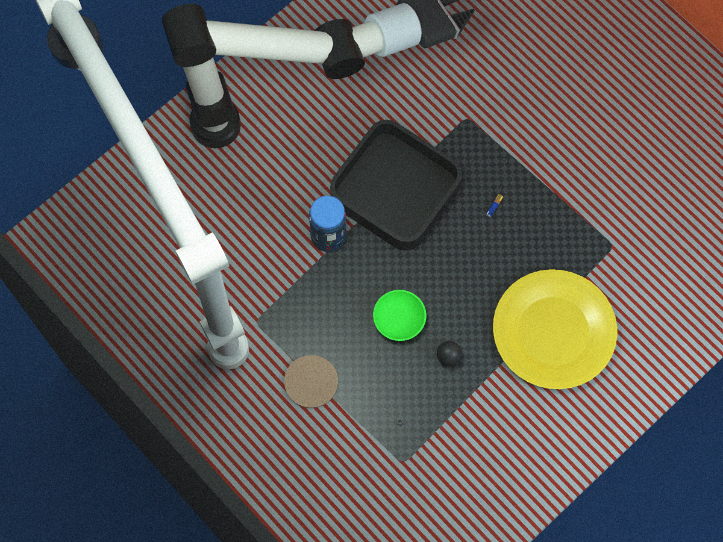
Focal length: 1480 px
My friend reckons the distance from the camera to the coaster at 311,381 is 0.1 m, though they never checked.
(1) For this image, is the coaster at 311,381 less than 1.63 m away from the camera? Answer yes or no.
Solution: no
